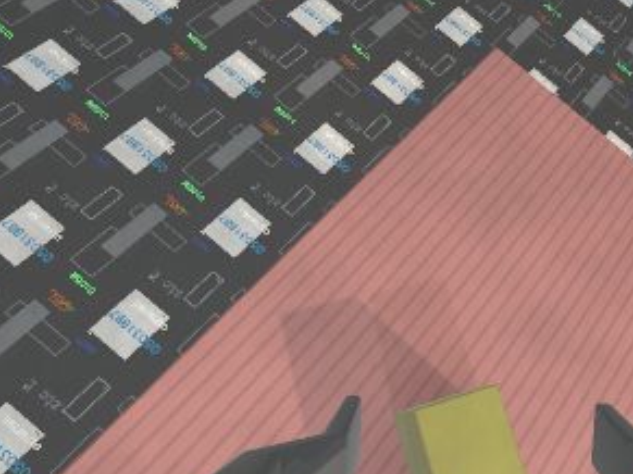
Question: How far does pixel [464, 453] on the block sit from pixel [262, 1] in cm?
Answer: Approximately 163.7 cm

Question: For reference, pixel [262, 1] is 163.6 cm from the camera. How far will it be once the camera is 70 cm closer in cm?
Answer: 93.6 cm

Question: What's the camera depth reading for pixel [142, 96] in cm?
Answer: Approximately 150.2 cm

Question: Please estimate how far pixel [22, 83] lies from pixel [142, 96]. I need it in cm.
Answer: Approximately 27.7 cm

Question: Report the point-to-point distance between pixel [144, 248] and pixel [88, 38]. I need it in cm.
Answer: Approximately 63.7 cm

